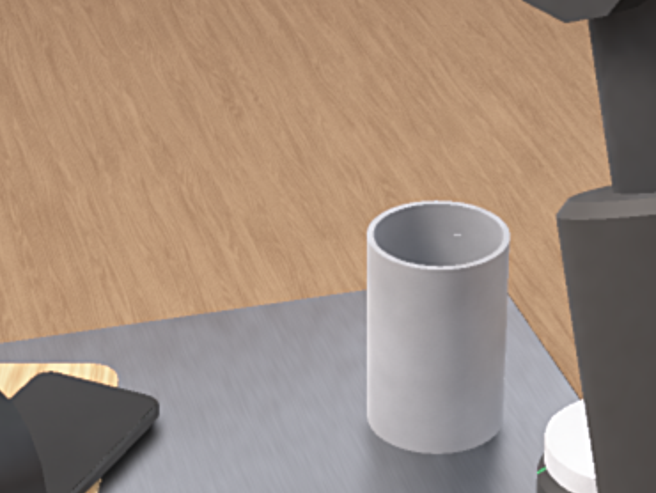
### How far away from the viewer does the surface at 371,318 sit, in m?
~1.129 m

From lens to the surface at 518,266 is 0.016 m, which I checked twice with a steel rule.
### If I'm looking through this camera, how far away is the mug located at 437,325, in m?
~1.103 m

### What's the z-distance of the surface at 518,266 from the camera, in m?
That 0.016 m doesn't fit this picture. I'd estimate 2.912 m.

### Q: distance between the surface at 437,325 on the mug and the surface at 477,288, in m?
~0.027 m

